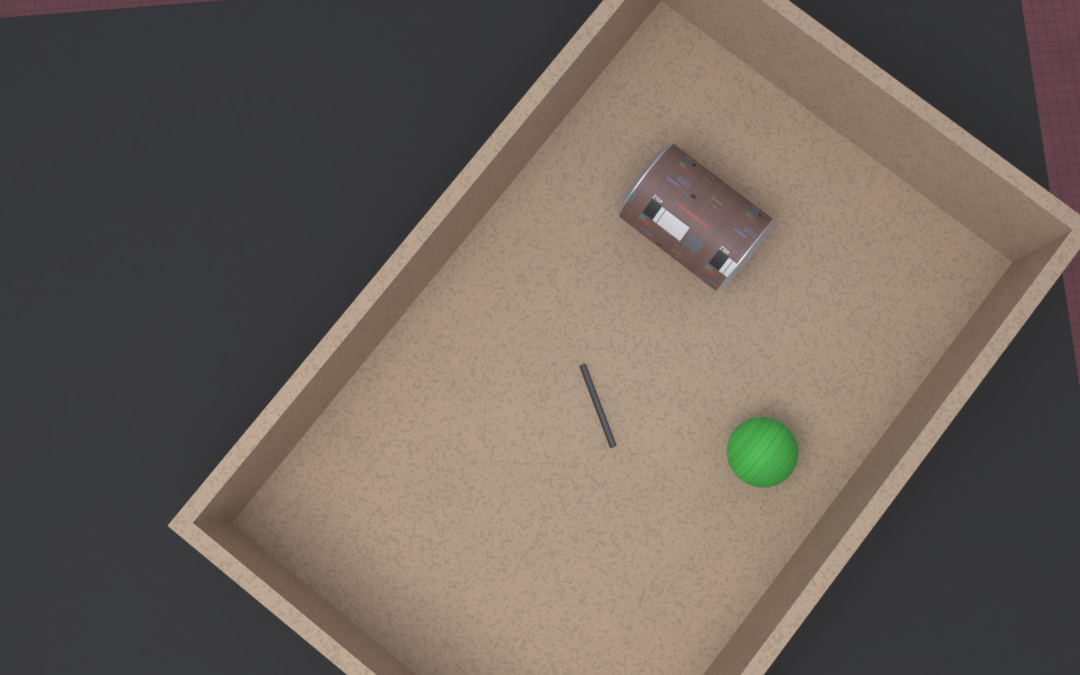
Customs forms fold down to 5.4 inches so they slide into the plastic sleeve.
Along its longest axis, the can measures 4.3 inches.
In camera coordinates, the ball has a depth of 37.7 inches.
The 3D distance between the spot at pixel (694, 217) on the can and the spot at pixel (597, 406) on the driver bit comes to 6.9 inches.
